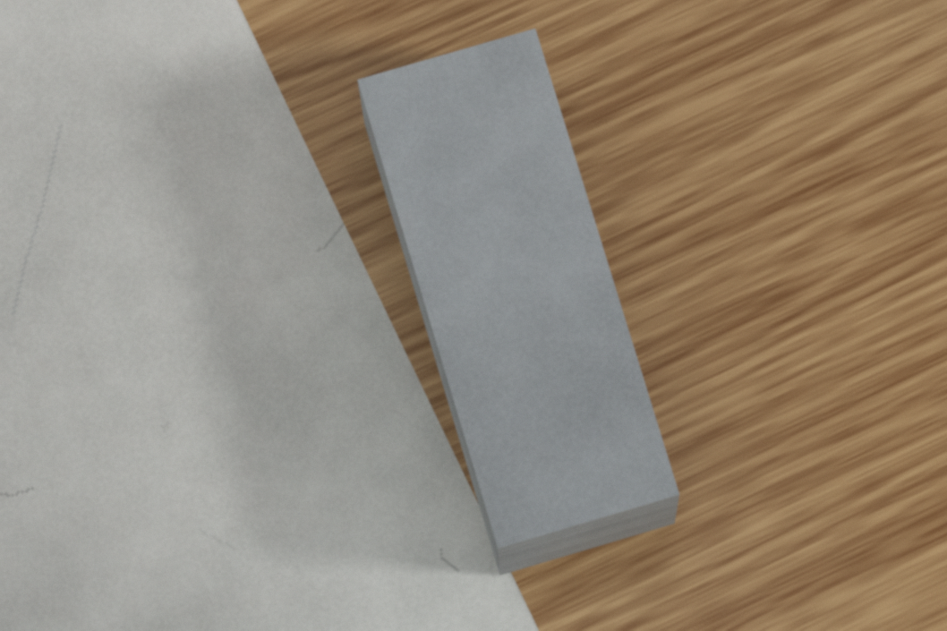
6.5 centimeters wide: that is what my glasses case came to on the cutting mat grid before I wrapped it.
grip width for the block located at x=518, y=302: 4 centimeters
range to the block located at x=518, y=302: 93.6 centimeters
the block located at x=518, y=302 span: 10.7 centimeters
